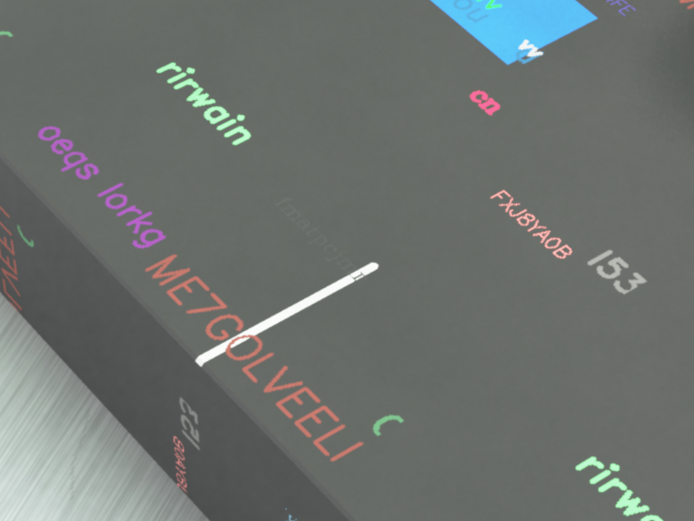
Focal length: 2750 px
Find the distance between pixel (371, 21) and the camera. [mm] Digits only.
662
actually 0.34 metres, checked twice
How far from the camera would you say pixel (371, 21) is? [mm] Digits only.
340
